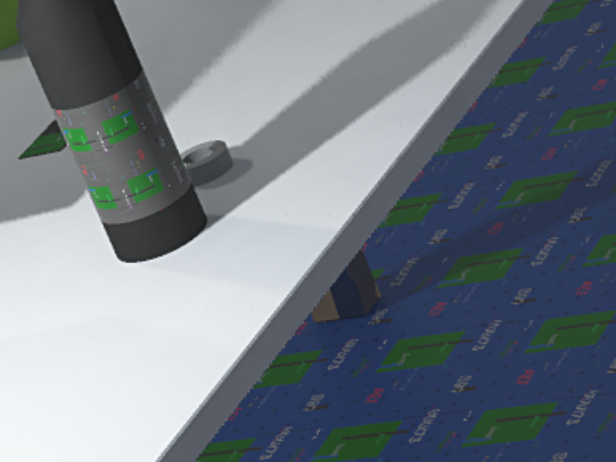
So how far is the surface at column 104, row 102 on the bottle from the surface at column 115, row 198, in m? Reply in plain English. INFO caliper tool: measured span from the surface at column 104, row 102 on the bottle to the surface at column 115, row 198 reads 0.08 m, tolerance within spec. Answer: I get 0.08 m.
